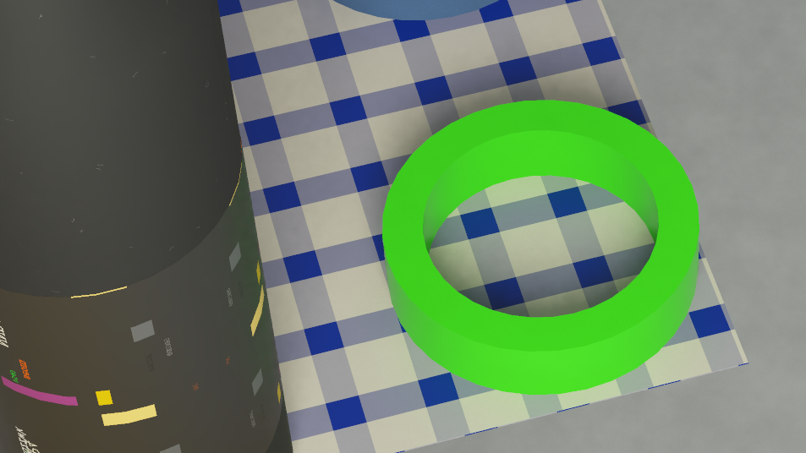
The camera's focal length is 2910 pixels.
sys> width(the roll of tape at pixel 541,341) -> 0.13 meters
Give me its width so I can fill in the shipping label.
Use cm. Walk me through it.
True span = 13.0 cm (as stated)
So the width is 13.0 cm.
